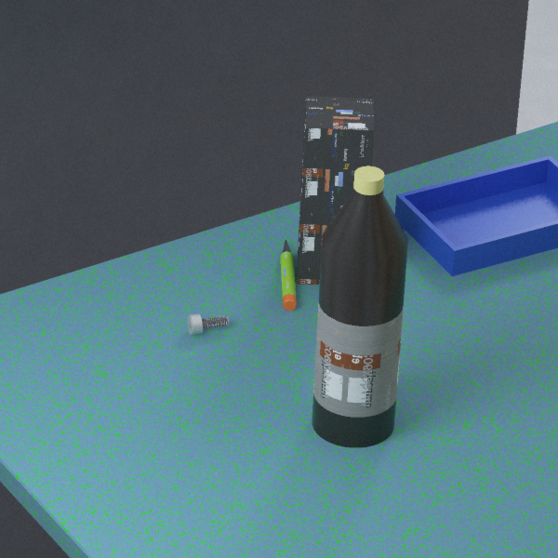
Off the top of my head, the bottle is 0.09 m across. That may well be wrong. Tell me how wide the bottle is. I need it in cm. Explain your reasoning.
Distance from the camera ≈ 316.1 cm
Edge pixels: (318, 304), (402, 309)
Span in the image = √((402 - 318)² + (309 - 304)²) = 84 px
Focal length ≈ 3070 px
Real span = distance from the camera · span in the image / focal length = 316.1 · 84 / 3070 = 8.6 cm
